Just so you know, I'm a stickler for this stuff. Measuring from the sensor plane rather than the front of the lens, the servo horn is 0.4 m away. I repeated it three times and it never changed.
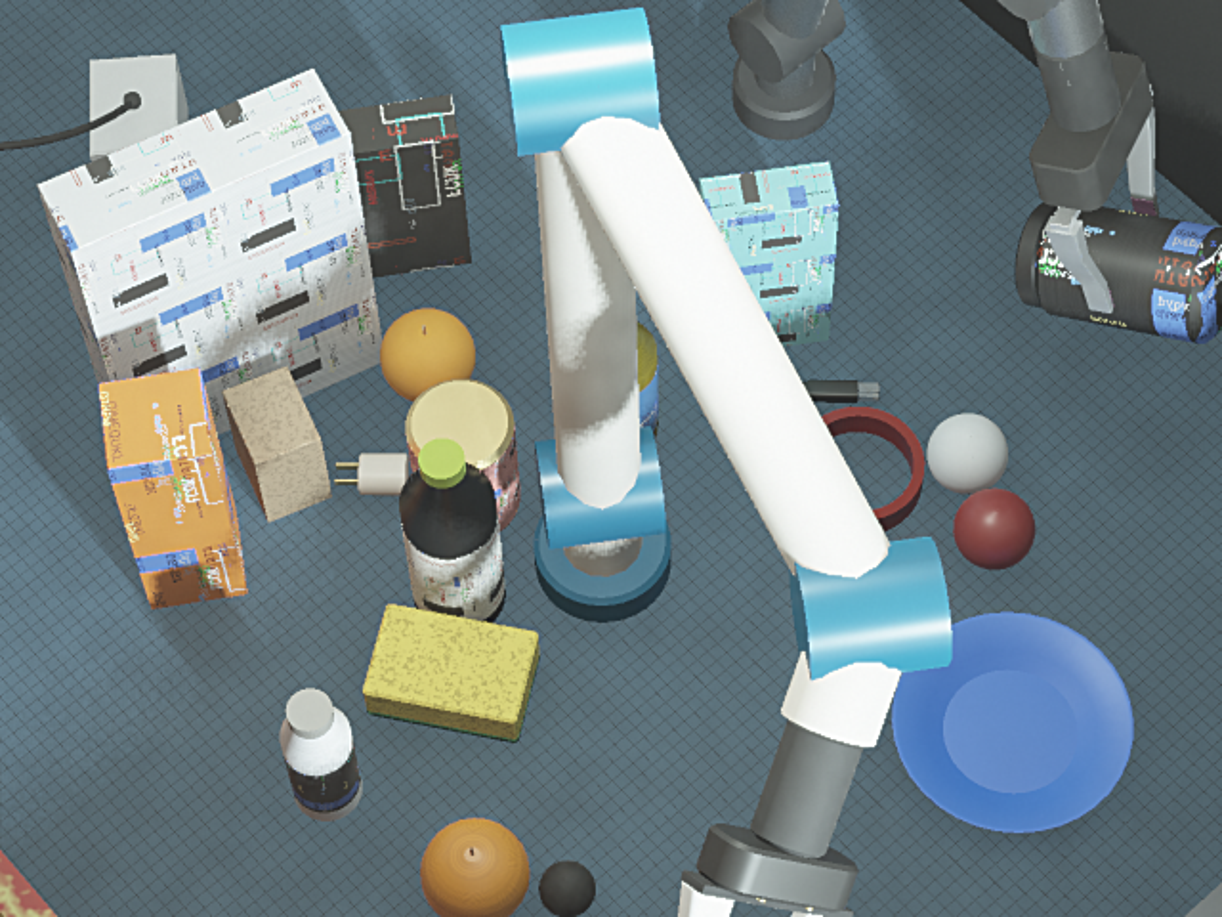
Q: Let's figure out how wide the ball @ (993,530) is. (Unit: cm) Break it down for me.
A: Depth ≈ 232.7 cm
Opposite edges: (953, 530), (1033, 530)
Span in the image = 1033 - 953 = 80 px
Focal length ≈ 3390 px
Real span = depth · span in the image / focal length = 232.7 · 80 / 3390 = 5.5 cm
